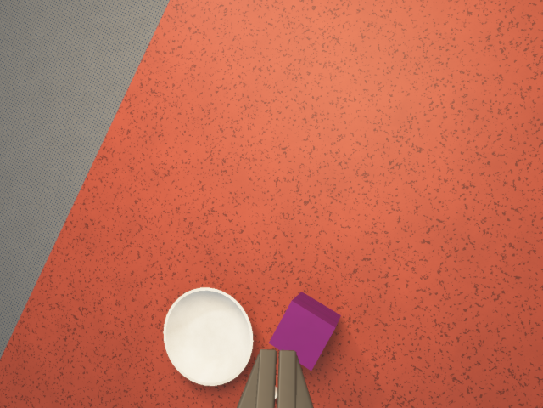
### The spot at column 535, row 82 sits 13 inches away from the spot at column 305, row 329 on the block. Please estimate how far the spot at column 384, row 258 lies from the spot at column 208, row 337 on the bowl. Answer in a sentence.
The spot at column 208, row 337 on the bowl and the spot at column 384, row 258 are 8.7 inches apart.

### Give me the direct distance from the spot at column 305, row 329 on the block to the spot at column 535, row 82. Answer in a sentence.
Taking depth into account, the spot at column 305, row 329 on the block and the spot at column 535, row 82 are 13 inches apart.

